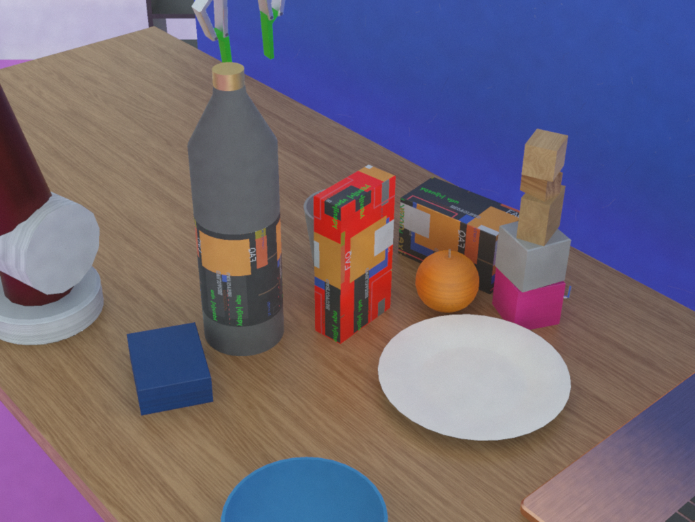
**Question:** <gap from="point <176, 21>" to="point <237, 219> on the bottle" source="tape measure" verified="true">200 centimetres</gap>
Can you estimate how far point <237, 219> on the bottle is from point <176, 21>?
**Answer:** 200 centimetres

